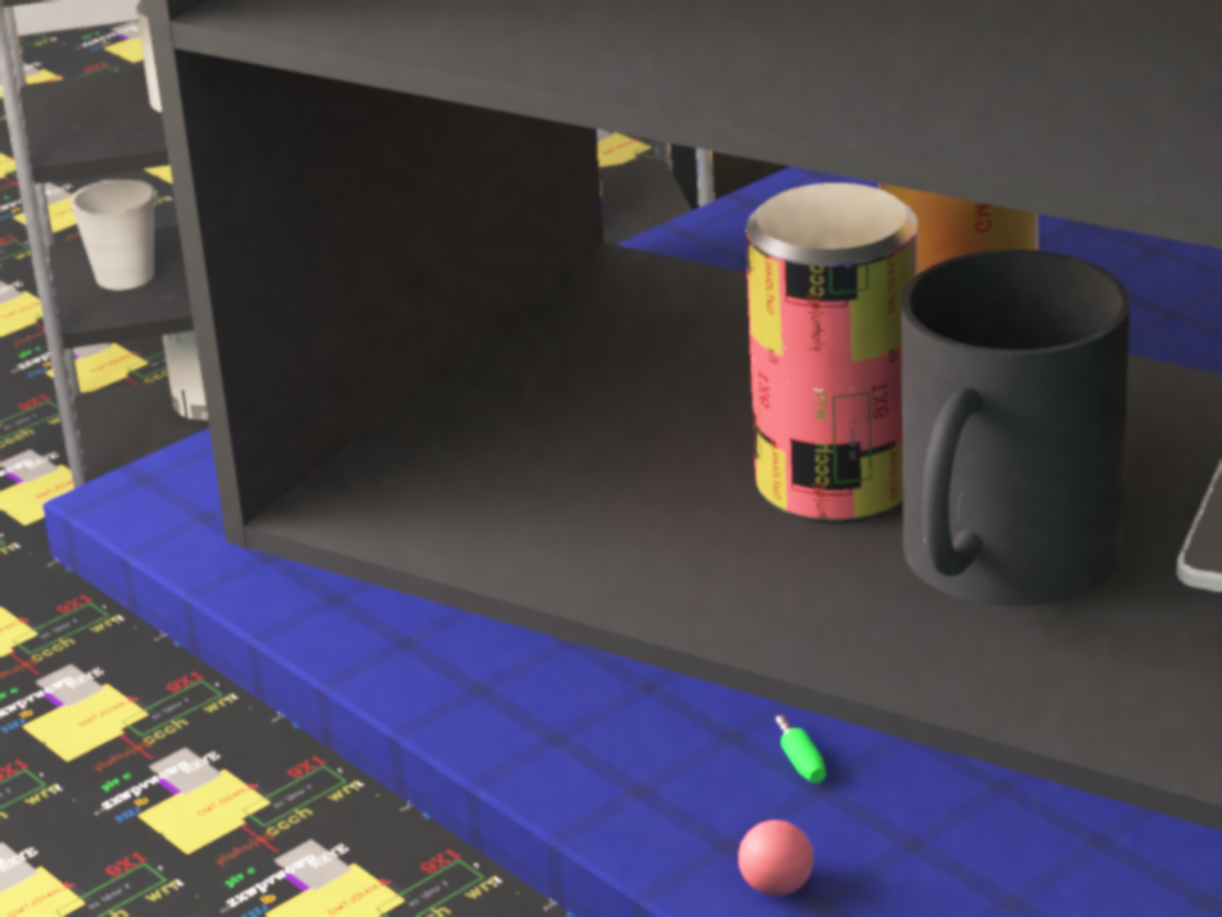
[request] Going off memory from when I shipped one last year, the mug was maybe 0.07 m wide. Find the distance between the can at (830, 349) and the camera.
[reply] Somewhere near 1.111 m.
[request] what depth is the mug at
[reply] Looks like 1.058 m.
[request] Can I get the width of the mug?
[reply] Close to 0.082 m.
